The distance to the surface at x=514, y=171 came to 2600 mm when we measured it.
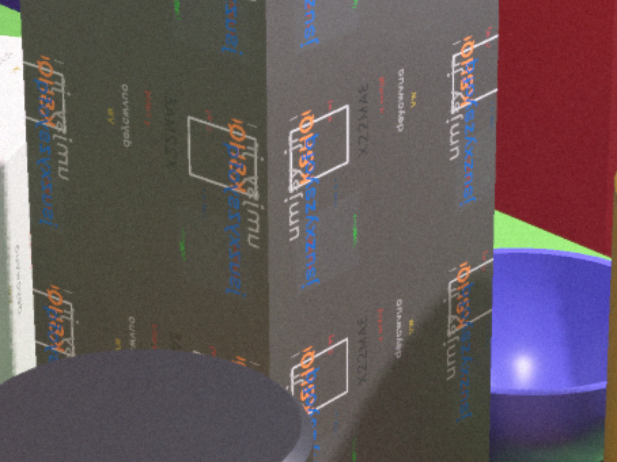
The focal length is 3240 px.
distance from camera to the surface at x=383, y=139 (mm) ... 693
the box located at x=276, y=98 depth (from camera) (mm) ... 660
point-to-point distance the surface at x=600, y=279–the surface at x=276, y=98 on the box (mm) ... 191
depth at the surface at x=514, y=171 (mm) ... 2600
